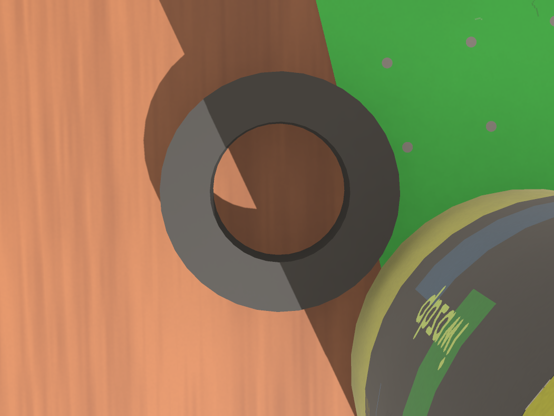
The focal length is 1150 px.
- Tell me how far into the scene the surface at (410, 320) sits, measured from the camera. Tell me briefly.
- Looks like 8.5 inches.
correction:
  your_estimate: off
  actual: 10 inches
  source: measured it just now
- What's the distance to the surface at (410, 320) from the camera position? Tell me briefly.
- 10 inches.
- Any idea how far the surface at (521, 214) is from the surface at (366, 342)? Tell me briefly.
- 2.4 inches
